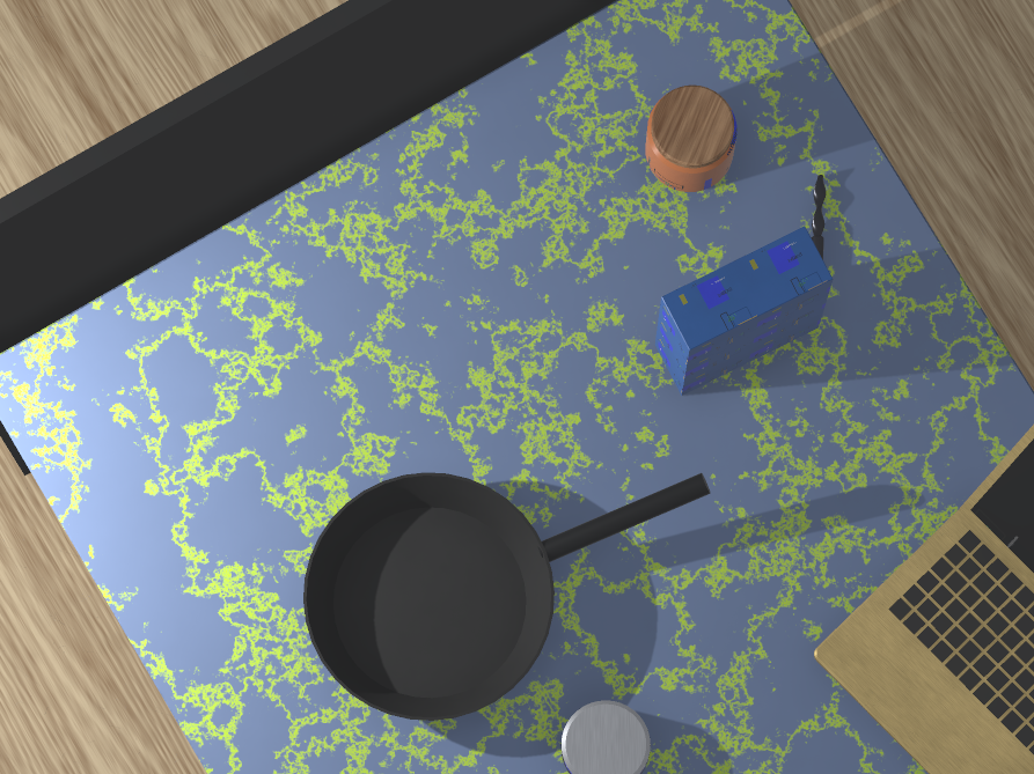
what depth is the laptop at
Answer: 4.4 m
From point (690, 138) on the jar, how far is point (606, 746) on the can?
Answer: 0.59 m
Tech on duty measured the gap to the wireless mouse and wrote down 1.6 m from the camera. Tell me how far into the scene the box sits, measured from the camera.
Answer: 4.25 m
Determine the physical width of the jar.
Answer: 0.08 m
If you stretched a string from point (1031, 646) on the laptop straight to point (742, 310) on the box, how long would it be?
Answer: 0.45 m
